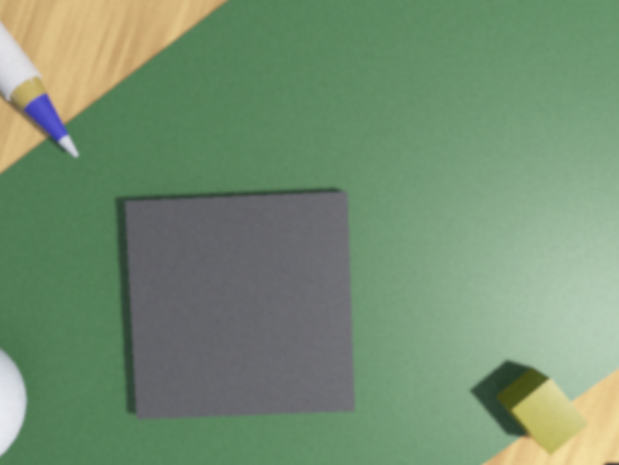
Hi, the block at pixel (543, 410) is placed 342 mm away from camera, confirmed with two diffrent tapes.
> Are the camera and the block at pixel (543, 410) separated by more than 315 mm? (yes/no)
yes
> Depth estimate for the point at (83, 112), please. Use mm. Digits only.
342
